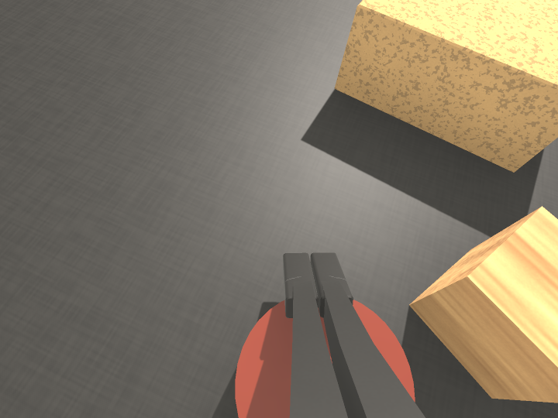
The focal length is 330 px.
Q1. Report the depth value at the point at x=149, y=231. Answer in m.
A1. 0.146

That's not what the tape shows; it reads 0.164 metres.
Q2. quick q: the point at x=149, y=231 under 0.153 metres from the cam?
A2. nope

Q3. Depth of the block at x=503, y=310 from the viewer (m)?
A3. 0.109

